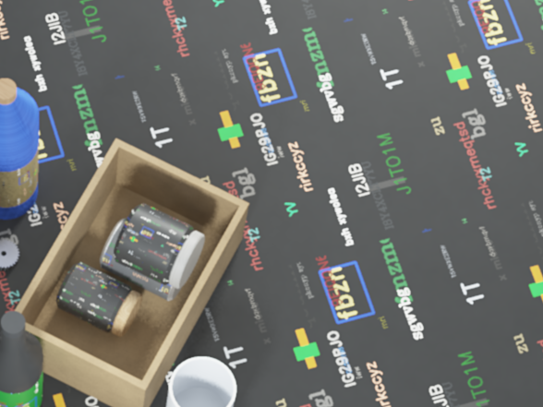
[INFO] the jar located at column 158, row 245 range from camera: 3.46 metres
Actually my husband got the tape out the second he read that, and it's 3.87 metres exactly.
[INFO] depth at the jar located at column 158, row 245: 3.87 metres
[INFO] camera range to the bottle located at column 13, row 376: 3.72 metres
